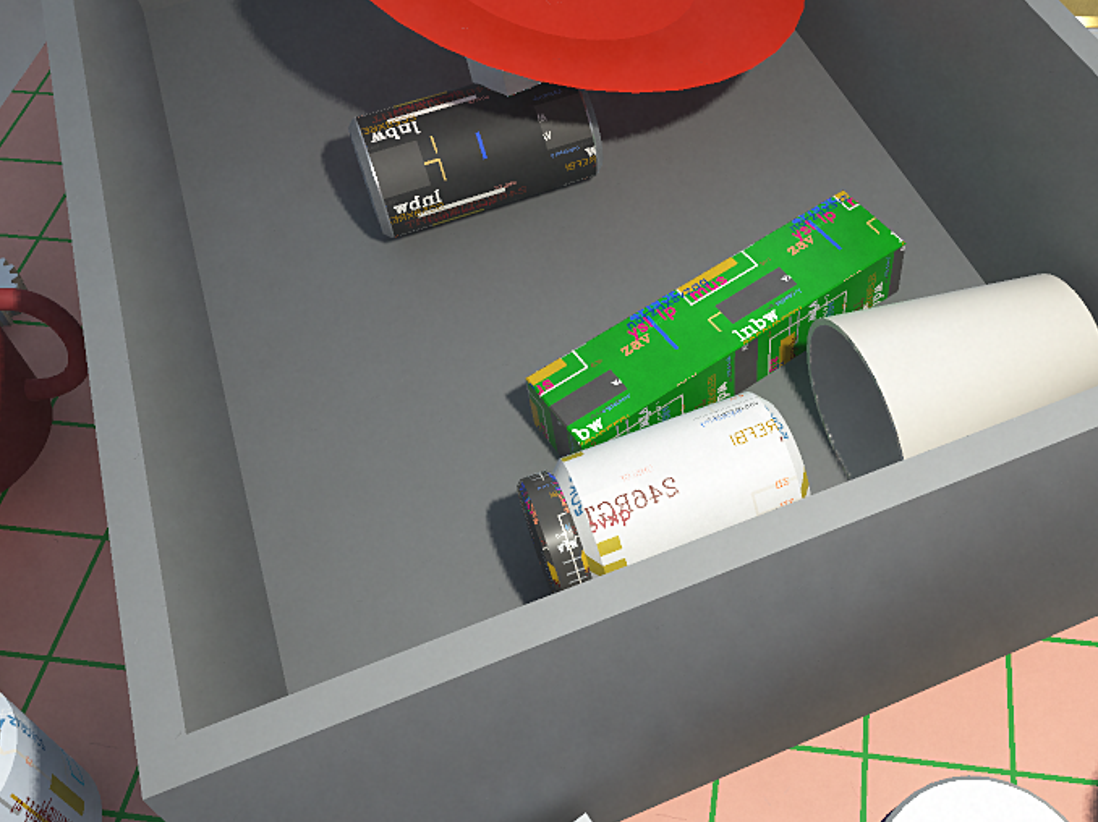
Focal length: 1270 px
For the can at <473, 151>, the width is 63 mm.
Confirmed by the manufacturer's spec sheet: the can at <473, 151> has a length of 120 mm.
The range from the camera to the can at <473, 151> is 642 mm.
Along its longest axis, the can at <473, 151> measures 120 mm.
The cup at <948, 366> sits 509 mm from the camera.
